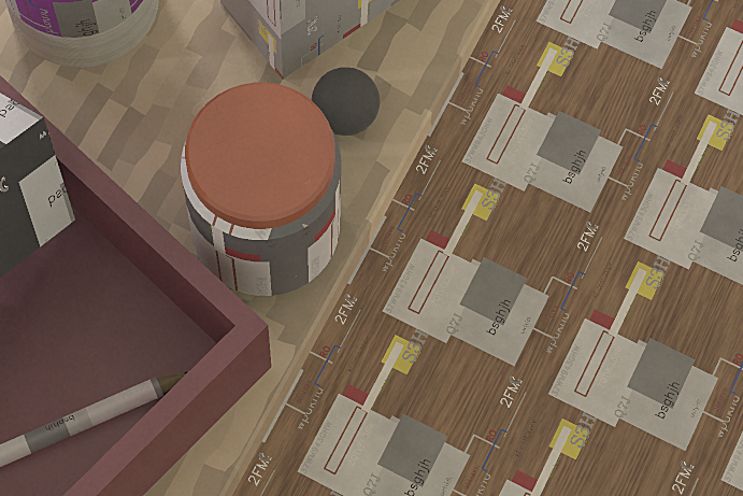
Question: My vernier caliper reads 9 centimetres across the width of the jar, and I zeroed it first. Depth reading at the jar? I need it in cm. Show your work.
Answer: Physical size = 9.0 cm (given)
Endpoints: (184, 189), (340, 189)
Apparent size = 340 − 184 = 156 px
Focal length ≈ 1950 px
Distance from the camera = focal length × physical size / apparent size = 1950 × 9.0 / 156 = 112.5 cm
